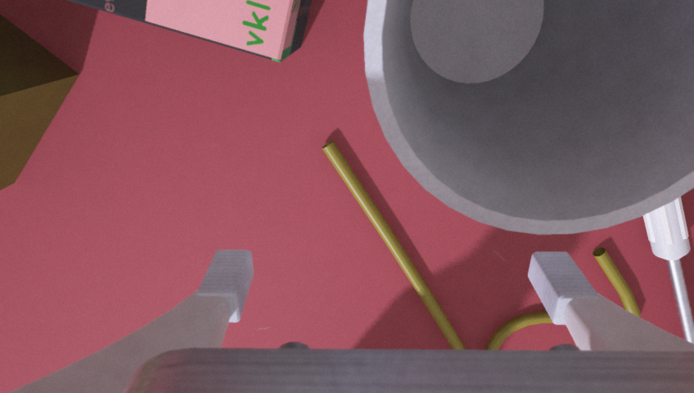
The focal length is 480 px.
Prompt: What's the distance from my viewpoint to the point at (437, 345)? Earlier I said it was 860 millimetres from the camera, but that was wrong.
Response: 218 millimetres

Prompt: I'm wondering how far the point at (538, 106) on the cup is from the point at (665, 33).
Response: 37 millimetres

